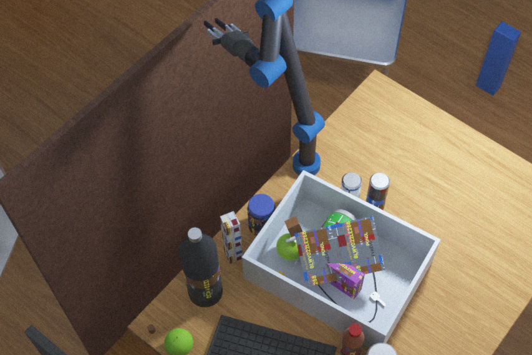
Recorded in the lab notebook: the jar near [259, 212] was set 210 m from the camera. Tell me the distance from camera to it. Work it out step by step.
210 m can't be right, so I'll go by the picture.
True size ≈ 9.6 cm
Edges: (248, 225), (268, 196)
Size in the image = √((268 - 248)² + (225 - 196)²) = 35 px
Focal length ≈ 800 px
Depth = focal length × true size / size in the image = 800 × 9.6 / 35 = 219.4 cm
